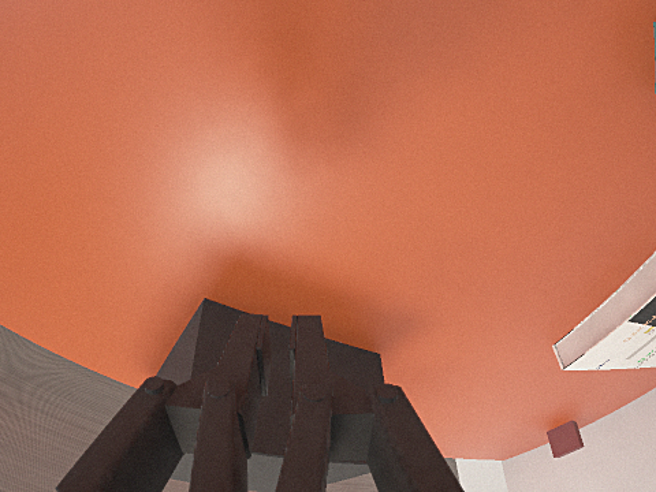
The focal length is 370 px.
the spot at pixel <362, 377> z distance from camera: 0.2m
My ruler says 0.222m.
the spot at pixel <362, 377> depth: 0.222m
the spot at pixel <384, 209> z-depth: 0.157m
